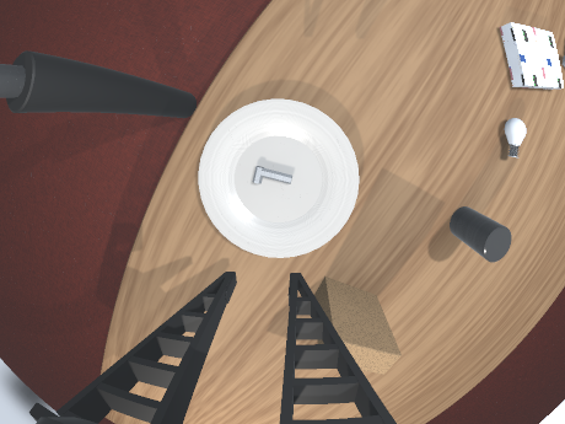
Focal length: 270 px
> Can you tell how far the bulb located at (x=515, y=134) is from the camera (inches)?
7.6 in.
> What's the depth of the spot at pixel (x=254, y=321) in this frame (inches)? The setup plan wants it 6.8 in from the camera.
11.7 in.
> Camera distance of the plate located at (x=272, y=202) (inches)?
9.9 in.
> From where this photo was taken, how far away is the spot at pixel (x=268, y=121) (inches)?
8.8 in.
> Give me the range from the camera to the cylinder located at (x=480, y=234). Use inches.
7.5 in.
